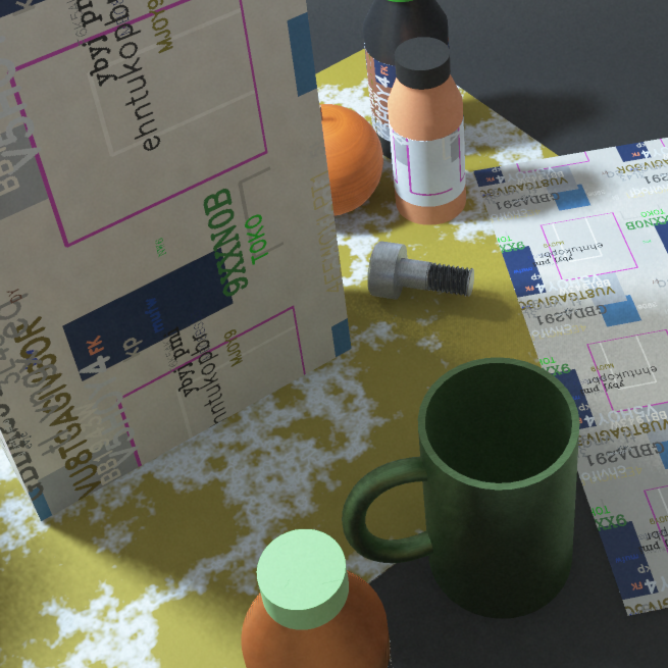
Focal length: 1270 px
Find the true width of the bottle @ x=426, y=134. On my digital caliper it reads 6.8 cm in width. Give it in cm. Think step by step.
True span = 6.8 cm, as given
No estimate is needed, so the answer is 6.8 cm.
